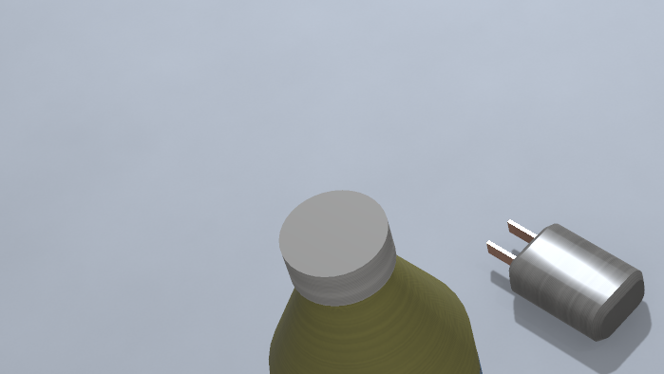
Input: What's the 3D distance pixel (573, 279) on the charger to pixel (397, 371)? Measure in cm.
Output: 17.2 centimetres.
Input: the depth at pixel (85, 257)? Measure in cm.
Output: 71 centimetres.
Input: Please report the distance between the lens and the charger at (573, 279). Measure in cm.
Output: 62.7 centimetres.
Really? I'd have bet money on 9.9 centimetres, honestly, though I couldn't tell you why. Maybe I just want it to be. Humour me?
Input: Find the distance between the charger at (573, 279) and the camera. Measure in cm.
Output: 62.7 centimetres.
